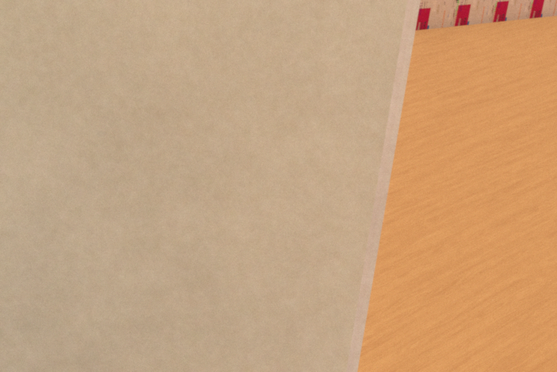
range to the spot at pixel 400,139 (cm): 274.8
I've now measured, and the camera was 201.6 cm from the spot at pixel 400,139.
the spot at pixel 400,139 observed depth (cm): 201.6
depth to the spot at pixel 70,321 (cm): 21.2
